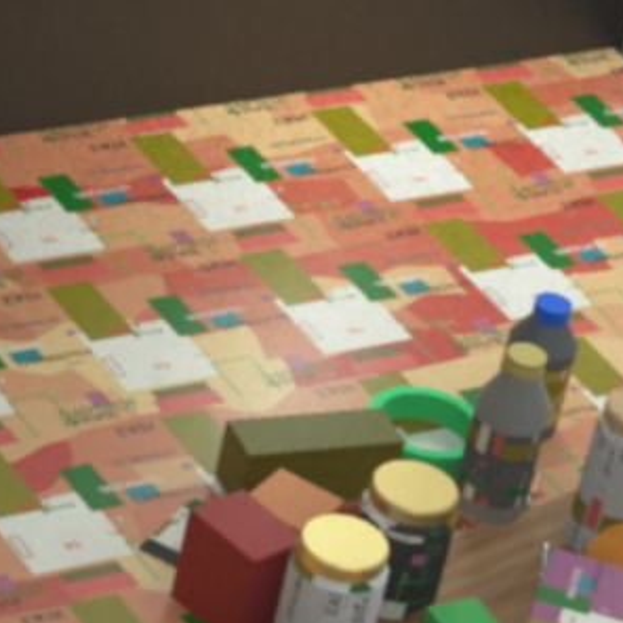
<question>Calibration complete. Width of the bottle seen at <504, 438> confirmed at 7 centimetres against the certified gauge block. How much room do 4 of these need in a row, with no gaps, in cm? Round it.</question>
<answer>28 centimetres</answer>
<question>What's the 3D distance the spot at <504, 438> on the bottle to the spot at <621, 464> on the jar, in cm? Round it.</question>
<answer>~12 centimetres</answer>
